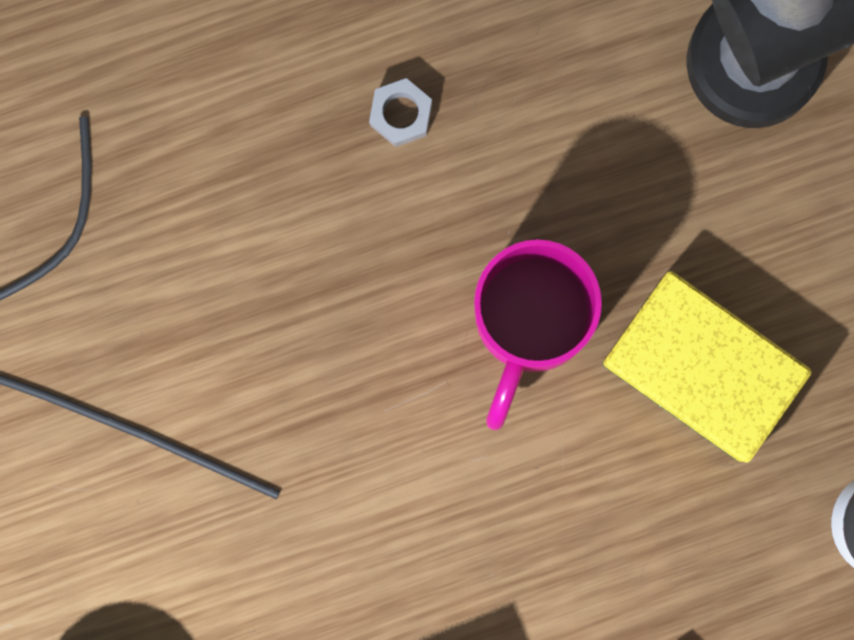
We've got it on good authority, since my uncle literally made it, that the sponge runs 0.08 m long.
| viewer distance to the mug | 1.05 m |
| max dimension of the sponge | 0.08 m |
